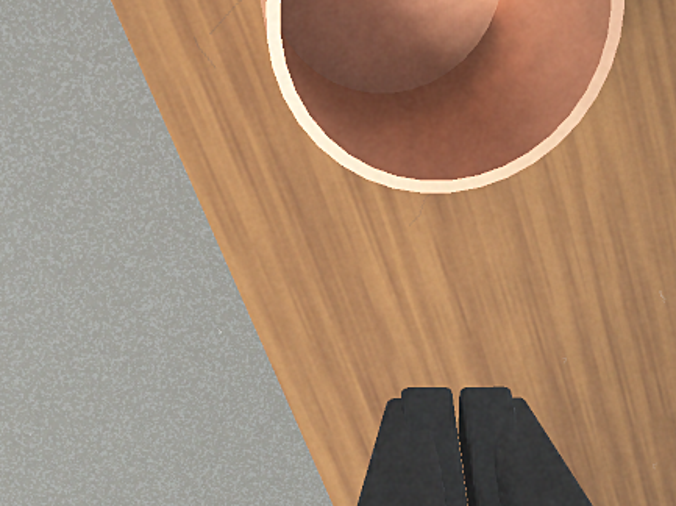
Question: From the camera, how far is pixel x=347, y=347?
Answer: approximately 35 centimetres

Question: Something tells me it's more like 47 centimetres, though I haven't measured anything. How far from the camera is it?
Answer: approximately 35 centimetres

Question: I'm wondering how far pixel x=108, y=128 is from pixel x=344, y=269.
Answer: approximately 9 centimetres

